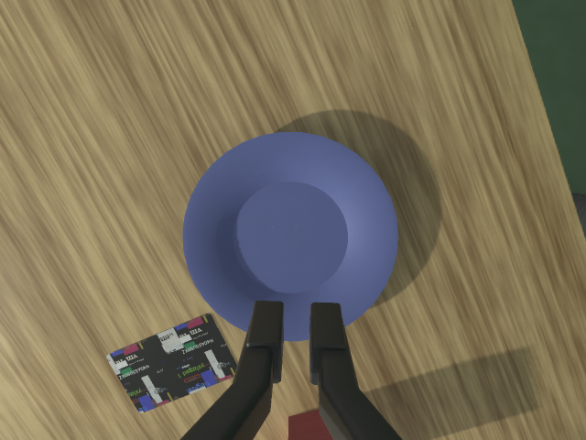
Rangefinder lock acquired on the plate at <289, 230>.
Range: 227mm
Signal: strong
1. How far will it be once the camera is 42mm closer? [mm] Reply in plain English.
It works out to 185mm.
